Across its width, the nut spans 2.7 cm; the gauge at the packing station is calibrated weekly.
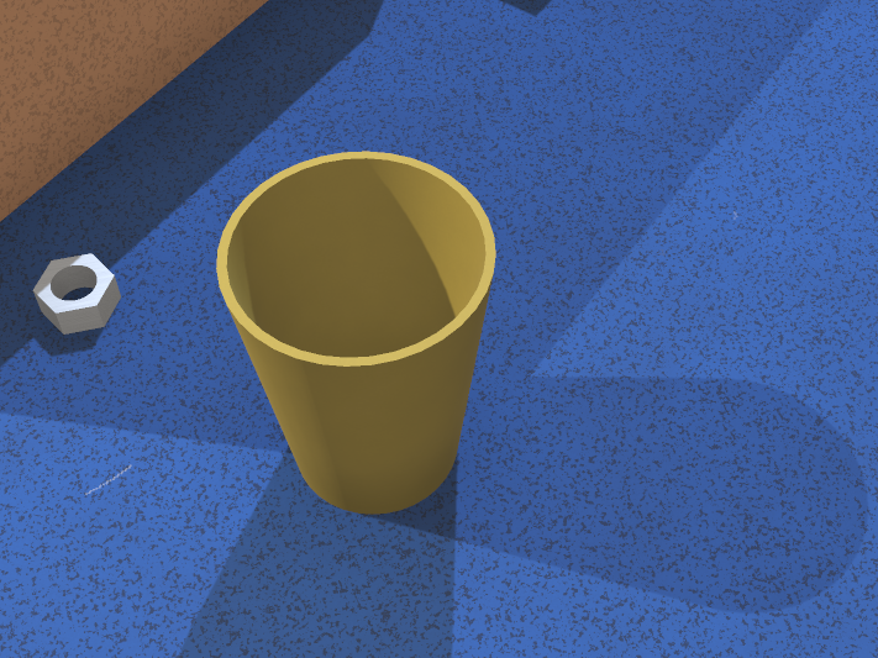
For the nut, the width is 2.7 cm.
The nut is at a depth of 49.5 cm.
